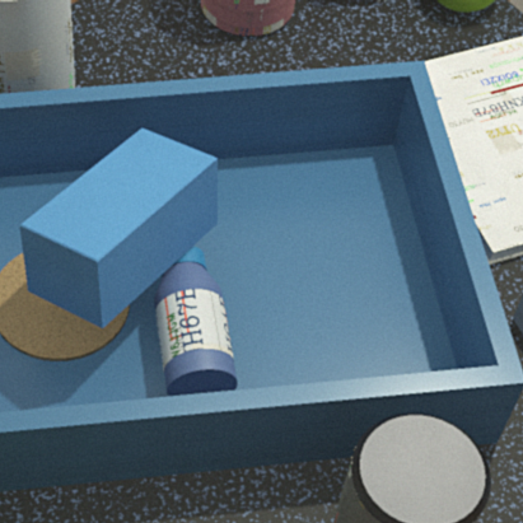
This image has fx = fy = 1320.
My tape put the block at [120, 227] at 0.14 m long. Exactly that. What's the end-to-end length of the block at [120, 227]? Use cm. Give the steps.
Real span = 14.0 cm (given)
There's nothing to calculate: the length is 14.0 cm.
